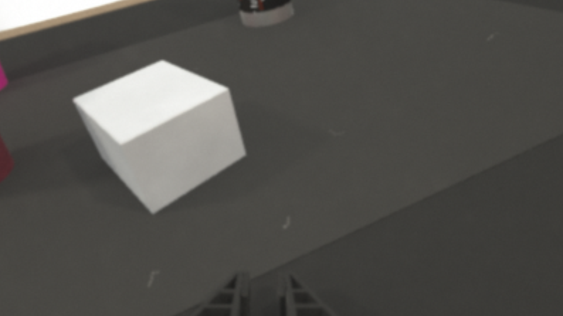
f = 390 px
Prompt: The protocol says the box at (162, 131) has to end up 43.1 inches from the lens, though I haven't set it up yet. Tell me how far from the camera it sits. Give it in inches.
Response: 7.1

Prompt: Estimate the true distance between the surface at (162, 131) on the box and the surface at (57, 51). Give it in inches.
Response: 15.2

